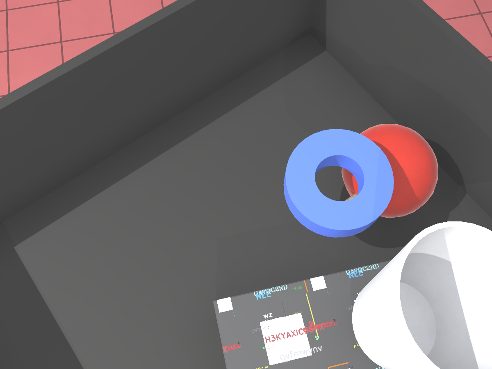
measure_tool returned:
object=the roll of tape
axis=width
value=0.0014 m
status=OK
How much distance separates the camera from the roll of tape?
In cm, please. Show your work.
0.0014 m can't be right, so I'll go by the picture.
True span: about 6.9 cm
Edge pixels: (289, 159), (386, 207)
Apparent span = sqrt((386 - 289)^2 + (207 - 159)^2) = 108 px
Focal length: about 520 px
Distance = focal length * true span / apparent span = 520 * 6.9 / 108 = 33.2 cm
